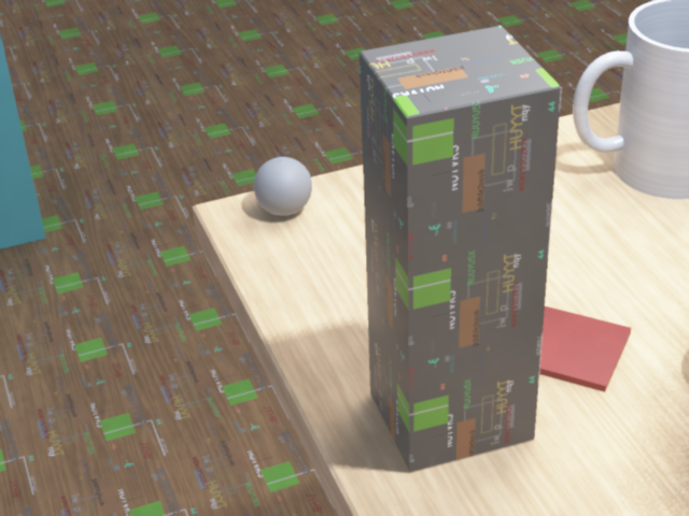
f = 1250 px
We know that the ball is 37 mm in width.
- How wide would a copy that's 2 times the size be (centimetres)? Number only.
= 7.4
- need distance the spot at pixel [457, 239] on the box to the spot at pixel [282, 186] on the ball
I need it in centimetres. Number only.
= 26.2
